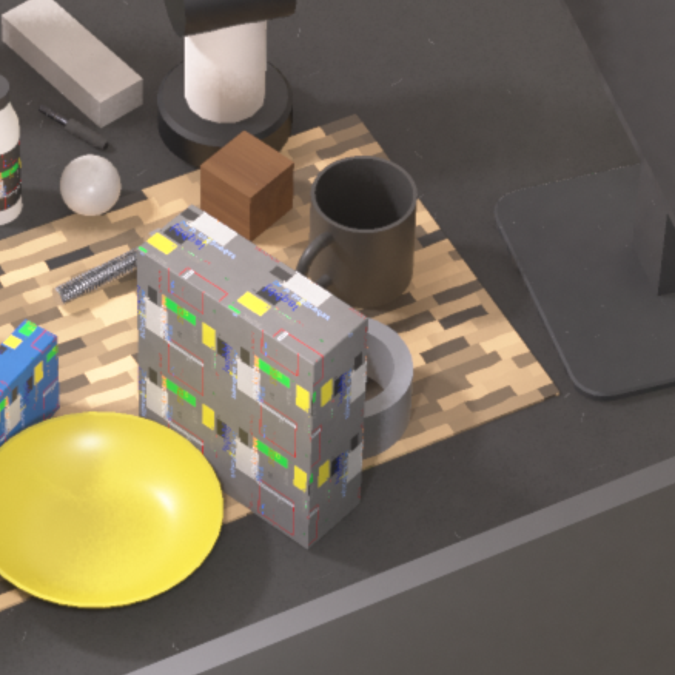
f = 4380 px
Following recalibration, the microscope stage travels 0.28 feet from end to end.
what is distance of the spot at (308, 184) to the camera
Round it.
11 feet
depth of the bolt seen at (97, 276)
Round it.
11 feet
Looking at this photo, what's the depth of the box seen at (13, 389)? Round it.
10 feet
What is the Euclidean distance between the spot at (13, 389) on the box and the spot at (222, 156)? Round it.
1 foot
